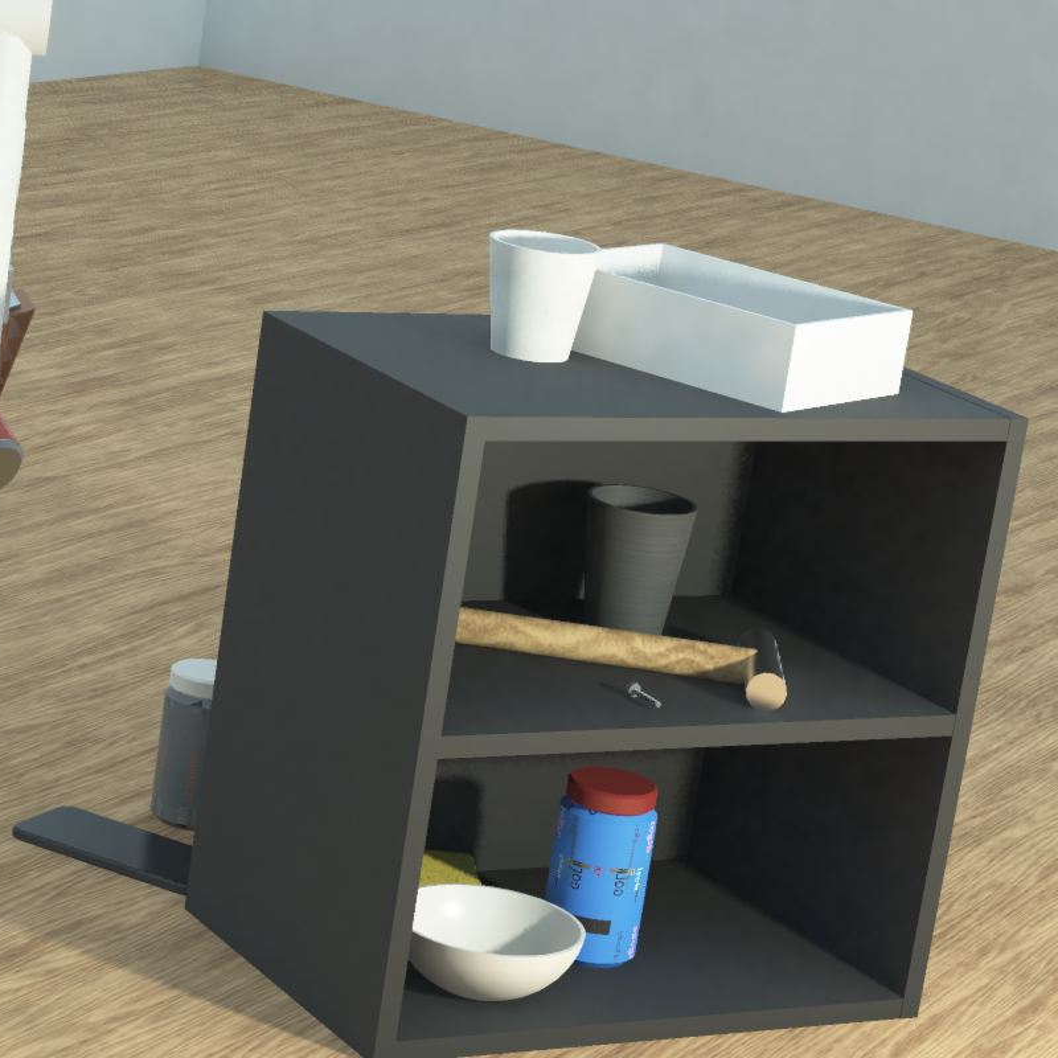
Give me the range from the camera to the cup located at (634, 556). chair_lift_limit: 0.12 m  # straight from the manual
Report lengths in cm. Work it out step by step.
Actual size: about 6.5 cm
Endpoints: (585, 551), (680, 565)
Size in the image = sqrt((680 - 585)^2 + (565 - 551)^2) = 96 px
Focal length: about 3830 px
Distance = focal length * actual size / size in the image = 3830 * 6.5 / 96 = 259.3 cm
